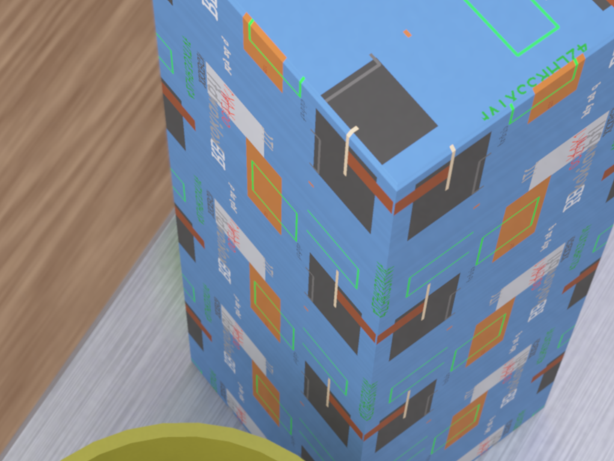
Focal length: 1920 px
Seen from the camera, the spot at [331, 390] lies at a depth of 41 cm.
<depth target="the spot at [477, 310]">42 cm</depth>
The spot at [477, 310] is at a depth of 42 cm.
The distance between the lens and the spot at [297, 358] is 45 cm.
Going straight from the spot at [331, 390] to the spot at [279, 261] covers 4 cm.
